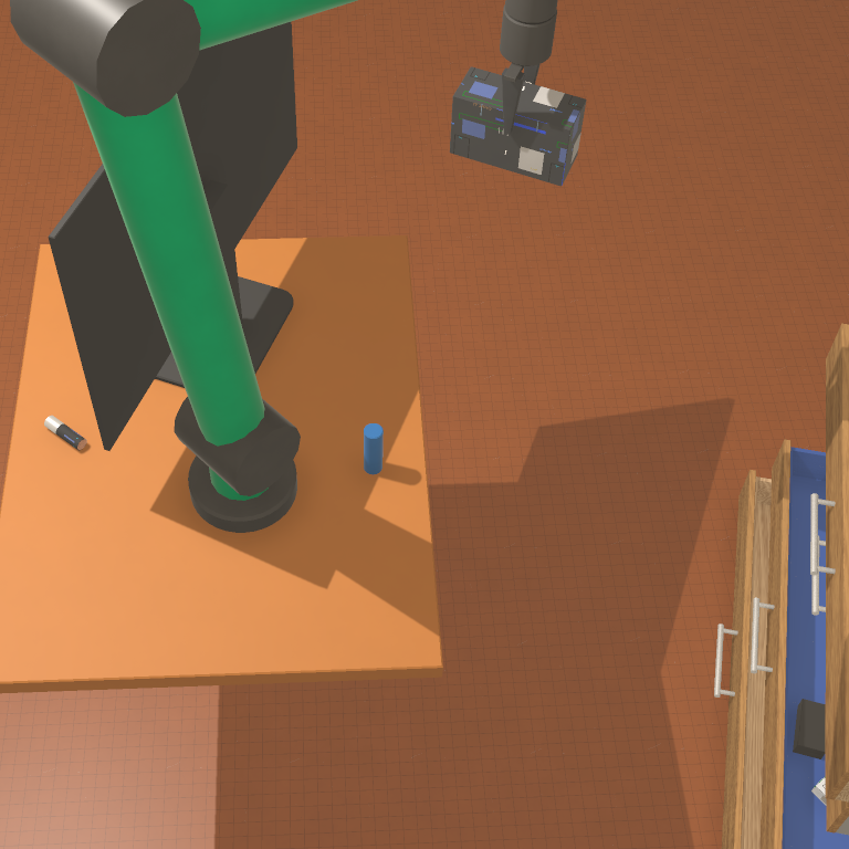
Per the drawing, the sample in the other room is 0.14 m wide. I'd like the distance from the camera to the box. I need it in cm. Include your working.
Actual size ≈ 11.3 cm
Edge pixels: (502, 168), (527, 83)
Size in pixels = sqrt((527 - 502)^2 + (168 - 83)^2) = 89 px
Focal length ≈ 1320 px
Distance from the camera = focal length * actual size / size in pixels = 1320 * 11.3 / 89 = 167.6 cm
